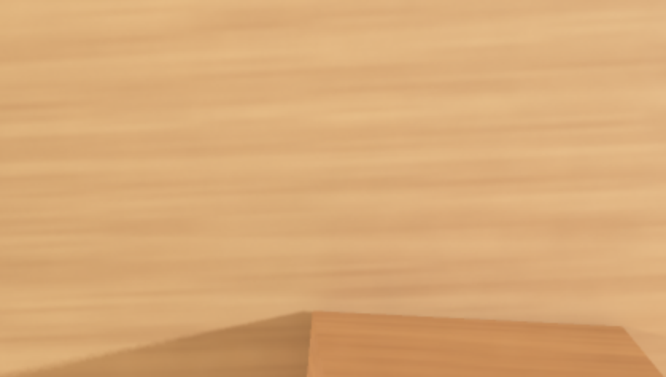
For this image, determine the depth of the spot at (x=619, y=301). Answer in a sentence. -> I'd say 17.7 cm.
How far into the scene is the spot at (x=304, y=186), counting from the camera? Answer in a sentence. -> Its depth is about 16.6 cm.
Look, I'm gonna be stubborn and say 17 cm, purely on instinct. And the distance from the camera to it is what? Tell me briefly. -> Estimated at 16.6 cm.
